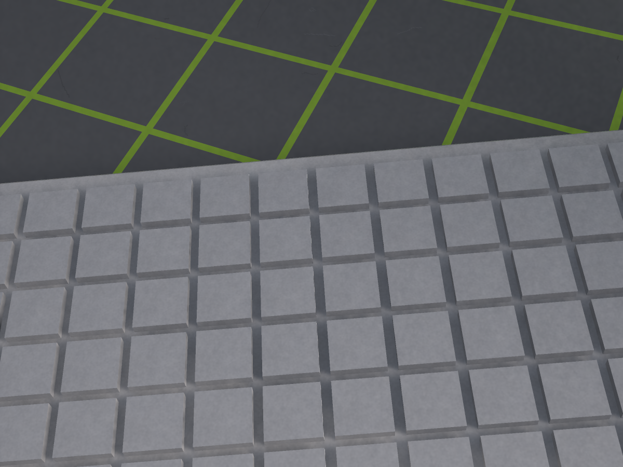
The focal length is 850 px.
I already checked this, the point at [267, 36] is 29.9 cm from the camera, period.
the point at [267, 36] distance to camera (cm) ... 29.9
